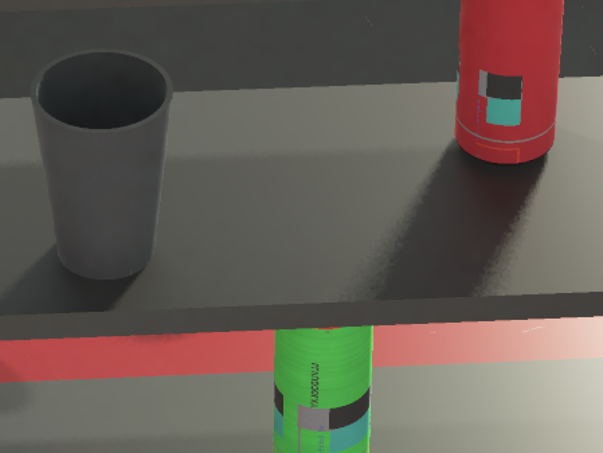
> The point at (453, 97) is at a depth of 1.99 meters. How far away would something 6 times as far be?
It works out to 11.94 meters.
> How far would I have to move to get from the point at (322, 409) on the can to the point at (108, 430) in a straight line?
0.15 meters
